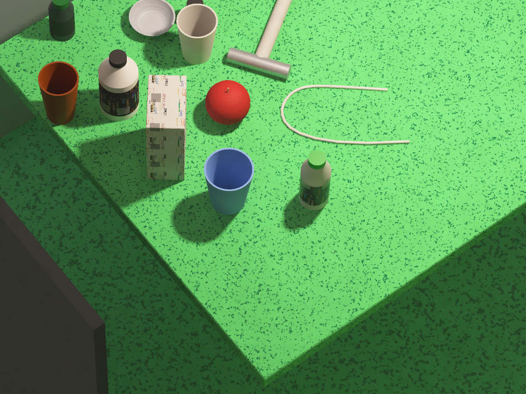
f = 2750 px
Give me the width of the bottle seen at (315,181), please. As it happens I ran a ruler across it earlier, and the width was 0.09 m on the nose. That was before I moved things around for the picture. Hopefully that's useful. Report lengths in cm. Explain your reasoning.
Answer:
Real size = 9.0 cm (given)
There's nothing to calculate: the width is 9.0 cm.
